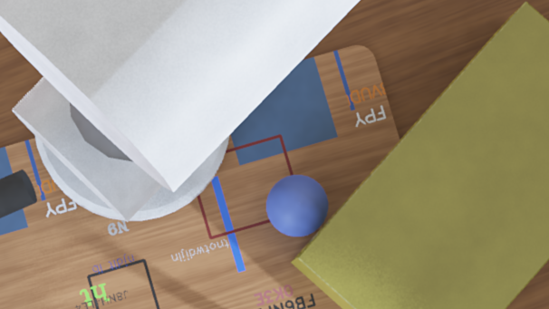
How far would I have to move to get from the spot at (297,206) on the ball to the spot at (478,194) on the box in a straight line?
It comes to 12 cm.

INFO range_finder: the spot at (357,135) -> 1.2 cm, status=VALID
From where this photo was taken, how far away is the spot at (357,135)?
About 150 cm, going by the photo. Is 1.2 cm a typo?

